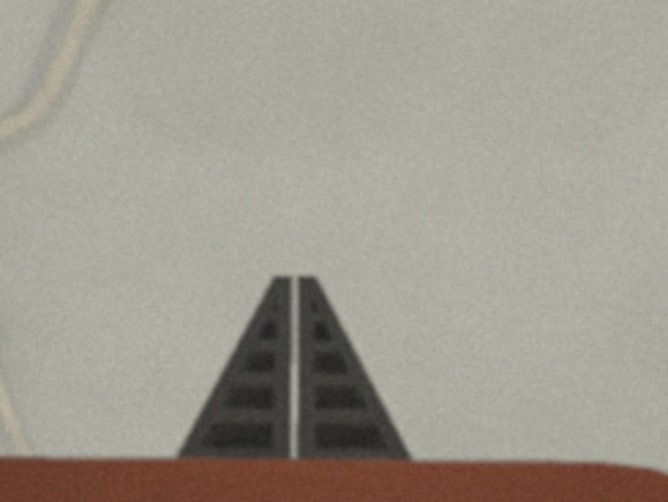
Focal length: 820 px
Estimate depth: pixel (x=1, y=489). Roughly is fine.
roughly 4 inches
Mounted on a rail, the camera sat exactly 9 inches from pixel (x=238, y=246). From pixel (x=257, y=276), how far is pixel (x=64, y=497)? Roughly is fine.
roughly 5 inches
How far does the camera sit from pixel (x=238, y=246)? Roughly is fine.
9 inches
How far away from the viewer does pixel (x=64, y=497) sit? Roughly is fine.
roughly 4 inches
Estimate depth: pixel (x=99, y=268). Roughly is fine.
roughly 9 inches
